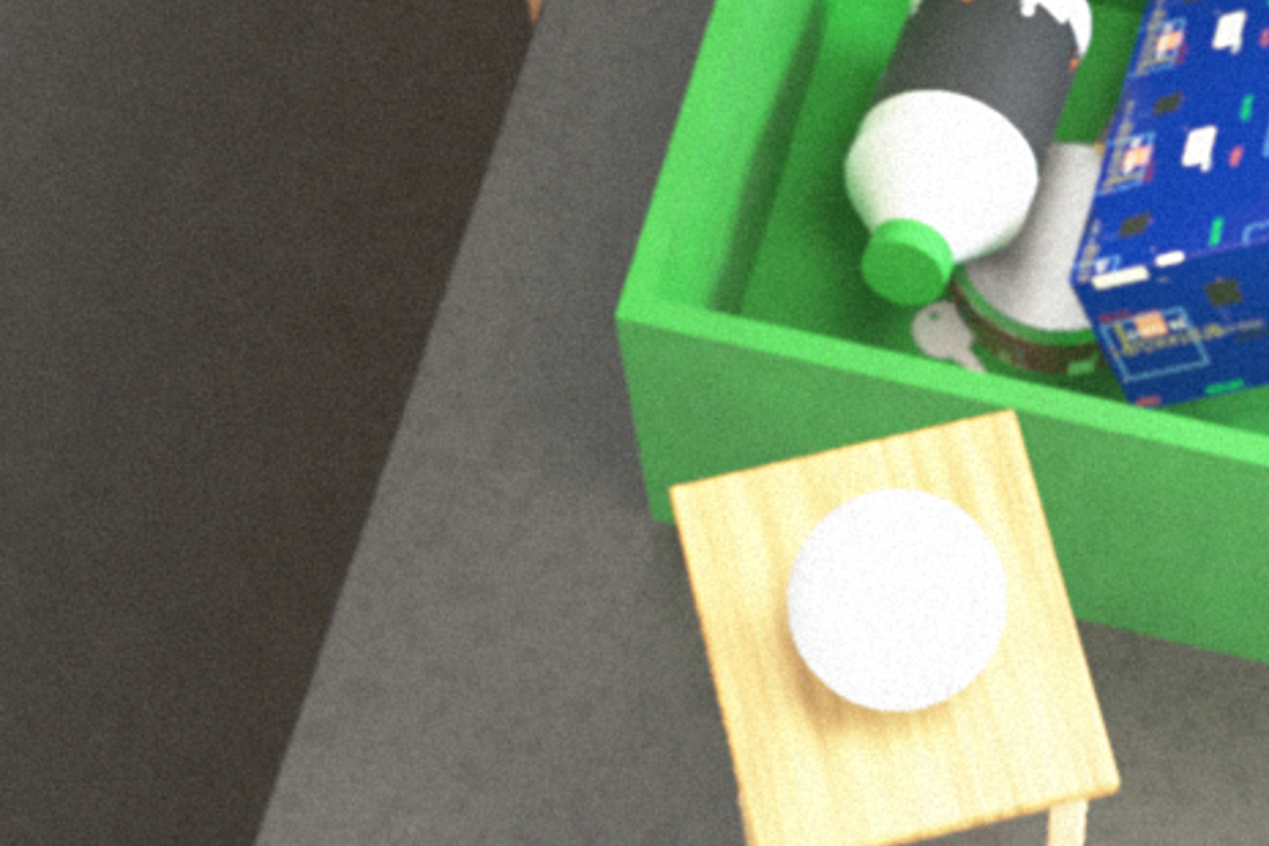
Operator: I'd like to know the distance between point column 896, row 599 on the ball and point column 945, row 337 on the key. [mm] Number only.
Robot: 440
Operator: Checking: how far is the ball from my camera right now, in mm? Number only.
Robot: 1015
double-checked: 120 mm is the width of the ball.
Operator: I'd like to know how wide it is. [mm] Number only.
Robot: 120
